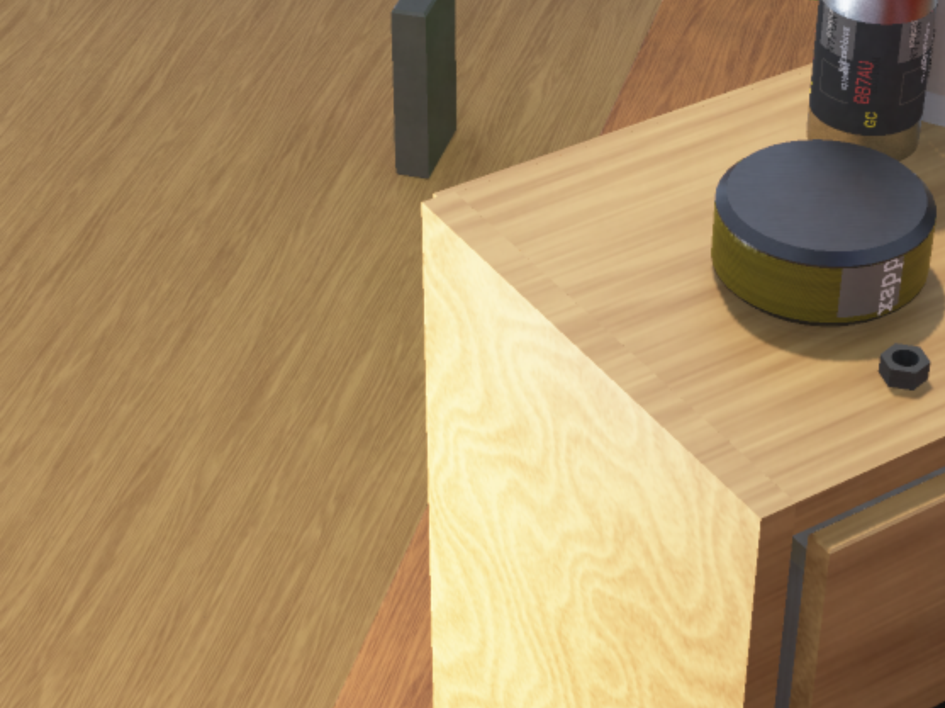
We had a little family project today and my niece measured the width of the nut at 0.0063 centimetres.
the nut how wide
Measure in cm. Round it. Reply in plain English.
It looks closer to 2 centimetres, so I'd double-check that 0.0063 centimetres.
